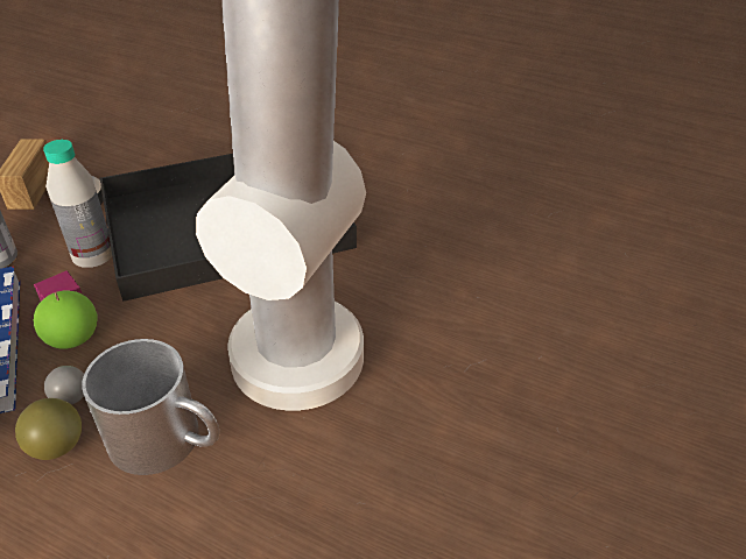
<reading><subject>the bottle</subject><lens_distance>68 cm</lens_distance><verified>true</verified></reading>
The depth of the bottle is 68 cm.
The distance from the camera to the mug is 51.9 cm.
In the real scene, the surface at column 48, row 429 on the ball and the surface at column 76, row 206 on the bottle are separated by 23.3 cm, point to point.
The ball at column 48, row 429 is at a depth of 53.4 cm.
